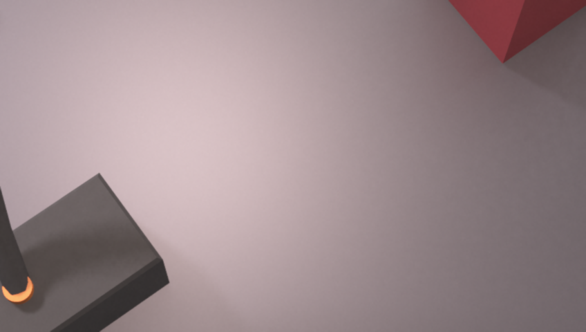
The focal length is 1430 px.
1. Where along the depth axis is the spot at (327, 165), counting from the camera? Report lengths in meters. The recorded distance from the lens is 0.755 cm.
It looks closer to 0.755 metres, so I'd double-check that 0.755 cm.
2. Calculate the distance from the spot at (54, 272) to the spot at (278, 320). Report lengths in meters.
0.118 metres.
